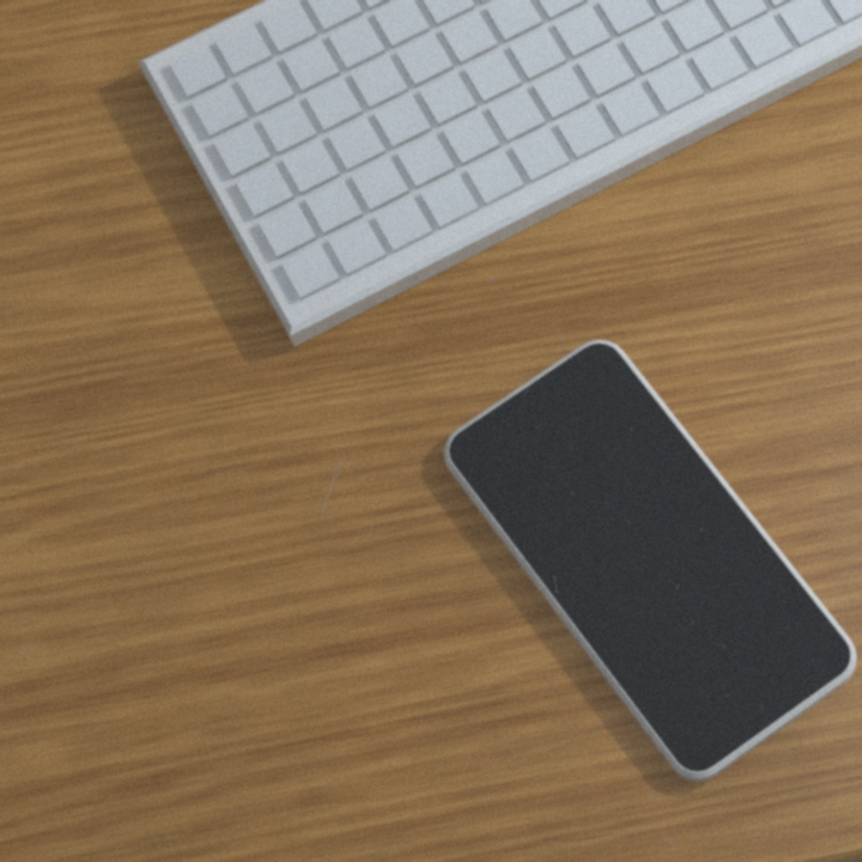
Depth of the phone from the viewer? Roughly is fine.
1.03m
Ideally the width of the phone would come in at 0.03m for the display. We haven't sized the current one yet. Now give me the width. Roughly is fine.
0.08m
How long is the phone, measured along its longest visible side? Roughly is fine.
0.16m
